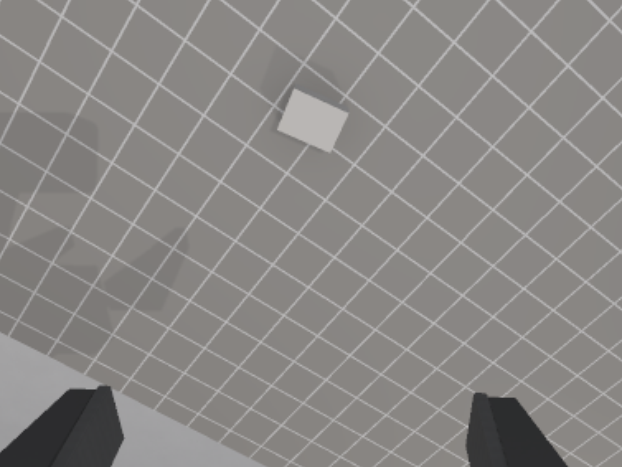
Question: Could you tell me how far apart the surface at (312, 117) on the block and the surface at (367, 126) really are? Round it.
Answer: about 4 cm

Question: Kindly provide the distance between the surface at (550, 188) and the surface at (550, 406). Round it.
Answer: about 21 cm

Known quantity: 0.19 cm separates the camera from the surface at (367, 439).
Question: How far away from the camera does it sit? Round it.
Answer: 0.19 cm can't be right. It looks like about 50 cm.

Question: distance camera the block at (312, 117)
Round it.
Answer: about 35 cm

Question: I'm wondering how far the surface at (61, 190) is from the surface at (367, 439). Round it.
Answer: about 33 cm

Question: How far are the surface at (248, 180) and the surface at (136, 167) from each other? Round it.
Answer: about 8 cm

